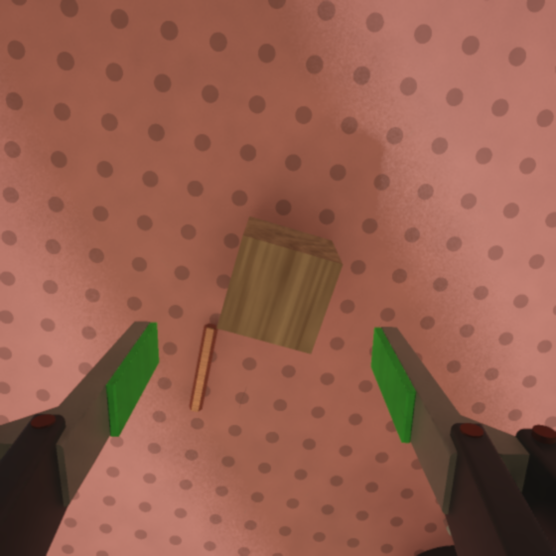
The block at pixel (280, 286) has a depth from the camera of 22.8 centimeters.
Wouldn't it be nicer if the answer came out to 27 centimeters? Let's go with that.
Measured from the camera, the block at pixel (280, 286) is 22.8 centimeters away.
